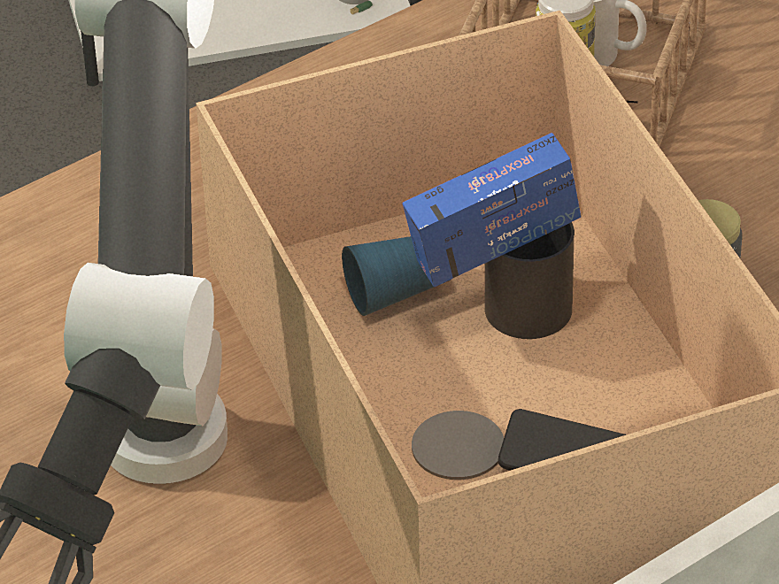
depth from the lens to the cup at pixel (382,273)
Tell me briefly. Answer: 9.8 ft from the camera.
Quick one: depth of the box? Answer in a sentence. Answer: It's 9.5 ft away.
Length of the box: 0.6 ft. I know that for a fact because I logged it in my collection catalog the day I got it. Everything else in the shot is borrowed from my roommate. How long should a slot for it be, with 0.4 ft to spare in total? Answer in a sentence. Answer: It works out to 1 ft.
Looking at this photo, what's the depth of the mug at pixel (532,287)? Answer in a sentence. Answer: That's 10.2 ft.
